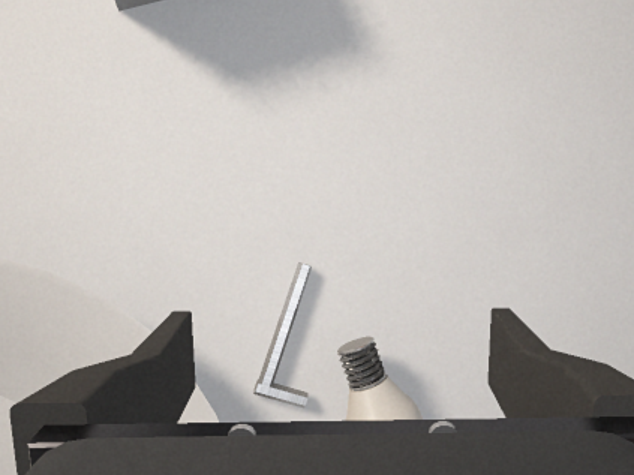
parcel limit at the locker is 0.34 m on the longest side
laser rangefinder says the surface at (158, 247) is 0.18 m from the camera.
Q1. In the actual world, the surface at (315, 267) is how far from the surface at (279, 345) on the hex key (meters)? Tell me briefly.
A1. It comes to 0.03 m.

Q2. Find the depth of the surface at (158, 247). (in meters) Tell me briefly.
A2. The stated value is 0.18 m.

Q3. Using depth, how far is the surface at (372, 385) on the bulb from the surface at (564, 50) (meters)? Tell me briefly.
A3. Straight line: 0.16 m.

